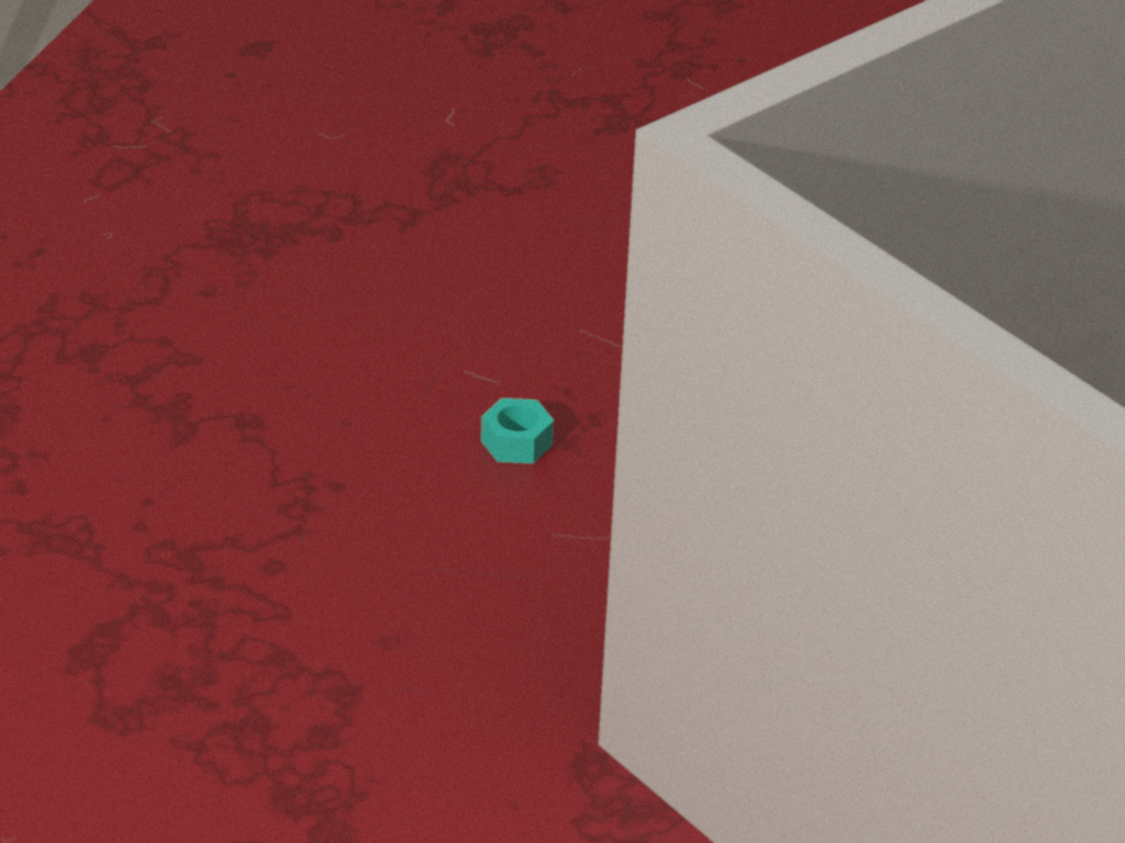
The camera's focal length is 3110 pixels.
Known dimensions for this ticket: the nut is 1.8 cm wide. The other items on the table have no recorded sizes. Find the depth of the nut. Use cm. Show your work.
True size = 1.8 cm (from the question)
Opposite edges: (481, 430), (552, 430)
Apparent size = 552 − 481 = 71 px
Depth = focal length × true size ÷ apparent size = 3110 × 1.8 ÷ 71 = 78.8 cm
